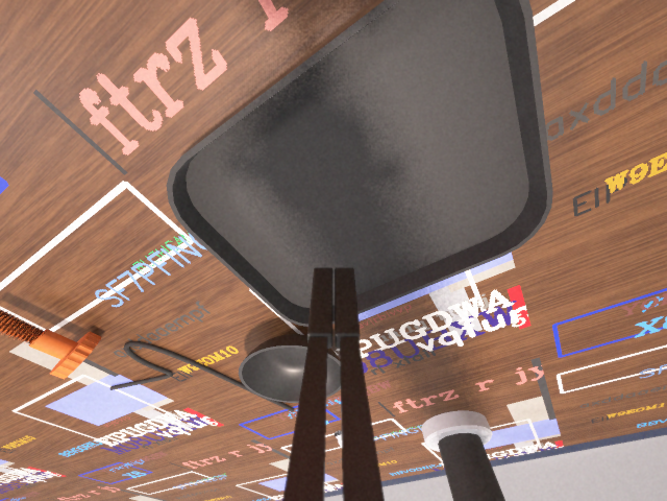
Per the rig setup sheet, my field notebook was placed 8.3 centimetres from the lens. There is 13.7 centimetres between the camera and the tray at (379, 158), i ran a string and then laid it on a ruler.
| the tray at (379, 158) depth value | 13.7 centimetres. |
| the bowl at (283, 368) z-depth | 24.7 centimetres. |
